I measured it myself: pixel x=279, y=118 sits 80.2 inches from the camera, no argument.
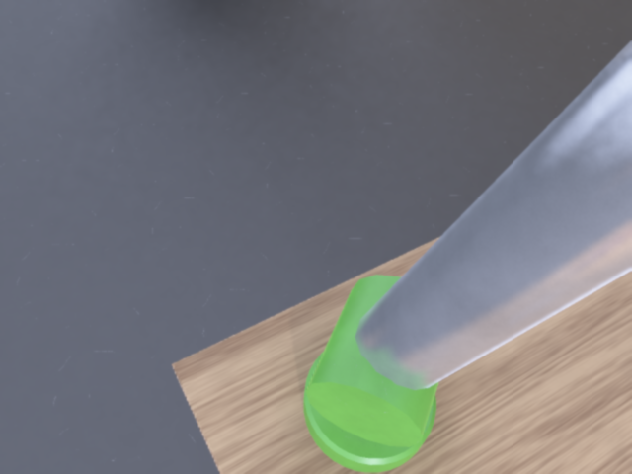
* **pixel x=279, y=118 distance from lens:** 80.2 inches.
